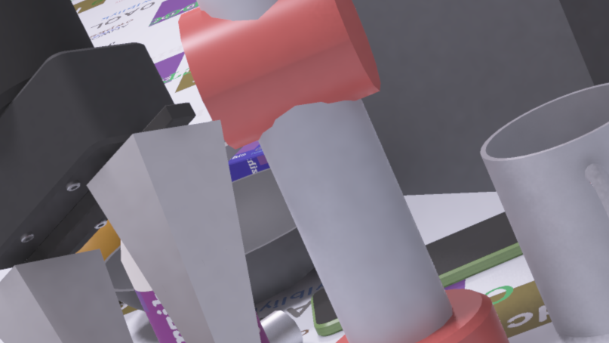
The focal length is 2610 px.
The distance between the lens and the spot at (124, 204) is 854 mm.
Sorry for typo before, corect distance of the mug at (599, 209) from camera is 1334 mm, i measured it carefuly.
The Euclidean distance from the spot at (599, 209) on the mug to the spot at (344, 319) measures 145 mm.
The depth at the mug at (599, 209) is 1334 mm.
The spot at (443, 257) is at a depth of 1564 mm.
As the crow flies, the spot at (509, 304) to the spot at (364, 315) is 136 mm.
